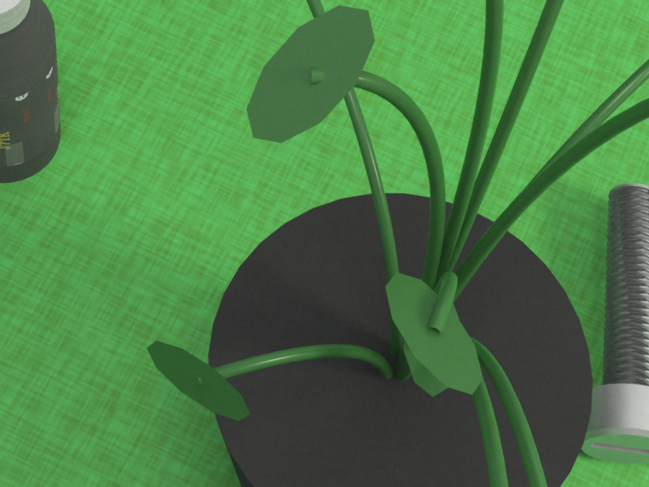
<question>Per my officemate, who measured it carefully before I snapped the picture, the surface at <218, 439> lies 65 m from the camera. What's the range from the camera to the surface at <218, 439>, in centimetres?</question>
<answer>It looks closer to 65 centimeters, so I'd double-check that 65 m.</answer>
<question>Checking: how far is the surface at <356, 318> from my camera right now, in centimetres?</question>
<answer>Around 55 centimeters</answer>
